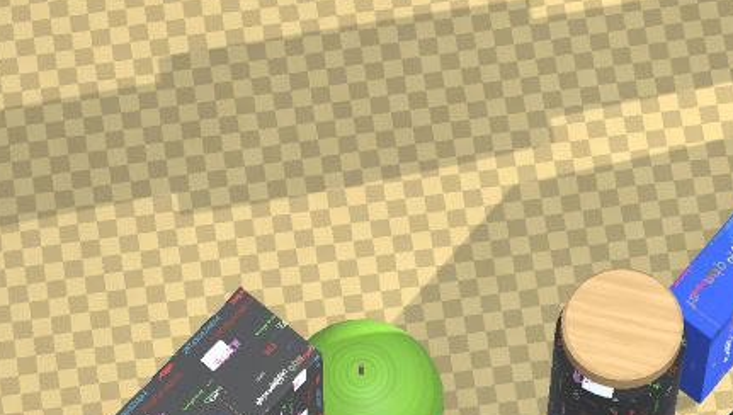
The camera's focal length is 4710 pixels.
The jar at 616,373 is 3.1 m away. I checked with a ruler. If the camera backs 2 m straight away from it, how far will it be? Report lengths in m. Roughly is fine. 5.1 m.
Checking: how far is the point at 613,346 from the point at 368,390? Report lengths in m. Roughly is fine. 0.2 m.
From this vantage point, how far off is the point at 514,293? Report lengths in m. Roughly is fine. 3.3 m.
